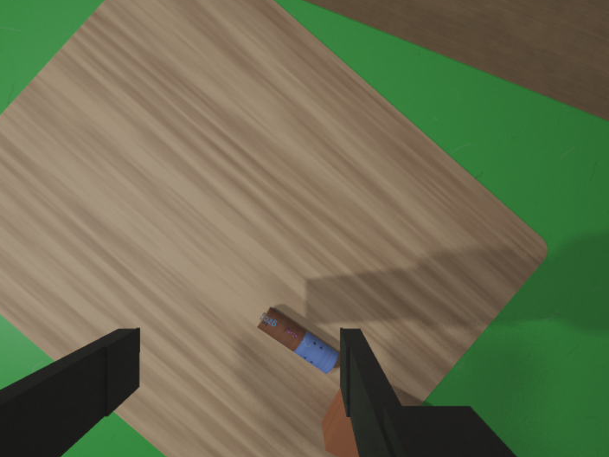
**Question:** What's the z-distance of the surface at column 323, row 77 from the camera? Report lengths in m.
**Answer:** 0.221 m.

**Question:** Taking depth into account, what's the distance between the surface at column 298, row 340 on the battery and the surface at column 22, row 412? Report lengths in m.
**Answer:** 0.14 m.

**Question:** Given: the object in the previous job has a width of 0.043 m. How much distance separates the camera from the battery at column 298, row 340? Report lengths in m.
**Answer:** 0.206 m.

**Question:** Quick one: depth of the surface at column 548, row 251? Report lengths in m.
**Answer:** 0.225 m.

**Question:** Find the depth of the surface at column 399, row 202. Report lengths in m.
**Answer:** 0.222 m.

